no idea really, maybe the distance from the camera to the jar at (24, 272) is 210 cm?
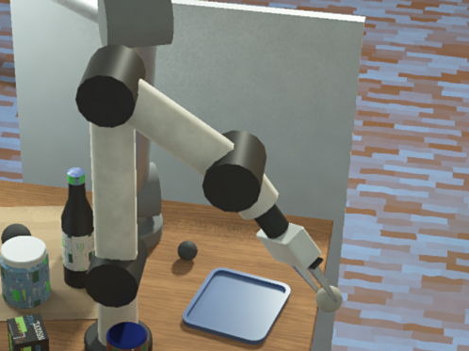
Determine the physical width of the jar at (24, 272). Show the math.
Distance from the camera ≈ 231.7 cm
Edges: (1, 273), (48, 270)
Apparent size = √((48 - 1)² + (273 - 270)²) = 47 px
Focal length ≈ 1340 px
Physical size = distance from the camera × apparent size / focal length = 231.7 × 47 / 1340 = 8.1 cm
